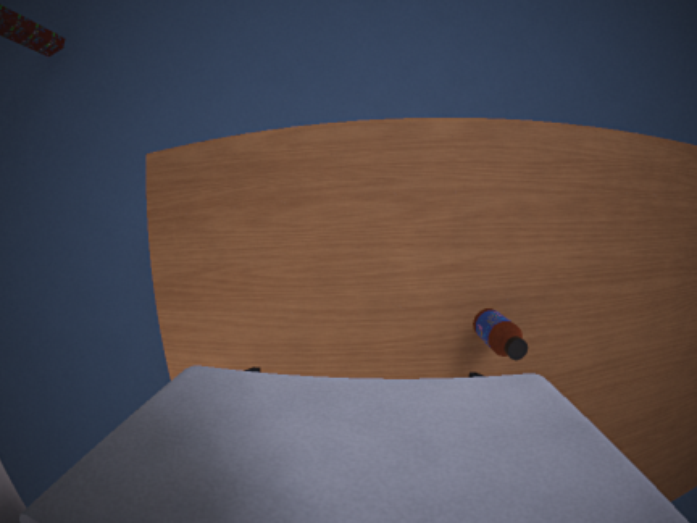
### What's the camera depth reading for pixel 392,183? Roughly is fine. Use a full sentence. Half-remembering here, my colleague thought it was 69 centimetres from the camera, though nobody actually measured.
The depth of pixel 392,183 is 51 centimetres.

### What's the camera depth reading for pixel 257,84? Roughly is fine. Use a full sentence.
Along the camera's viewing axis, pixel 257,84 is 135 centimetres out.

